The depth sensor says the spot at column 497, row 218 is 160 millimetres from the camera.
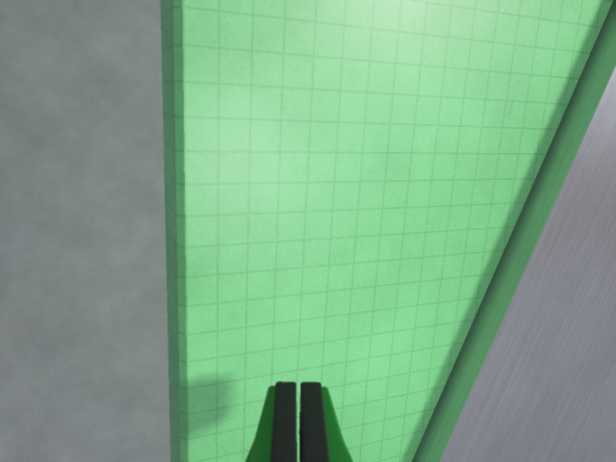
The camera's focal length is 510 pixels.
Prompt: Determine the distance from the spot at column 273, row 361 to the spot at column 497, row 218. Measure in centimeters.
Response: about 8.2 cm

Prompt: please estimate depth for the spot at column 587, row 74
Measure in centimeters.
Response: about 15.6 cm

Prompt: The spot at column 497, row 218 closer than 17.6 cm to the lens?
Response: yes

